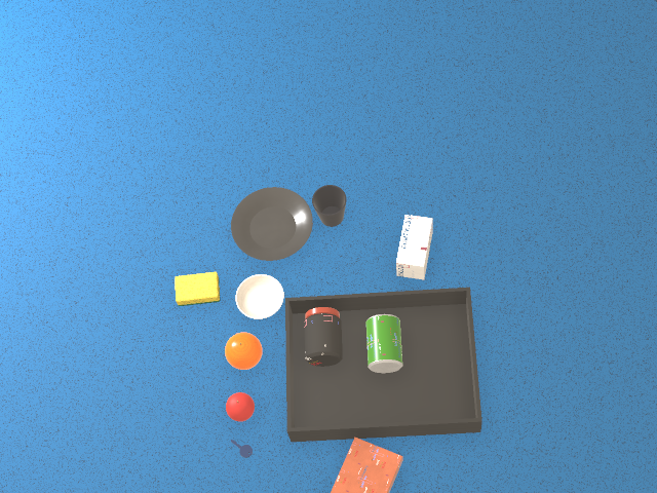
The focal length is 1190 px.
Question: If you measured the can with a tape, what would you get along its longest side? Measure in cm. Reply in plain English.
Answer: 12 centimeters.

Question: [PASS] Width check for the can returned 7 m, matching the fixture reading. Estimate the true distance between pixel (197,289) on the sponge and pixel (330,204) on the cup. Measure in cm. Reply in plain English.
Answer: My estimate is 36 centimeters.

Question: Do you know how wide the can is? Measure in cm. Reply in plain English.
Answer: About 7 centimeters, going by the photo. Is 7 m a typo?

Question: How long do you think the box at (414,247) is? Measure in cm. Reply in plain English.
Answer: Probably 13 centimeters.

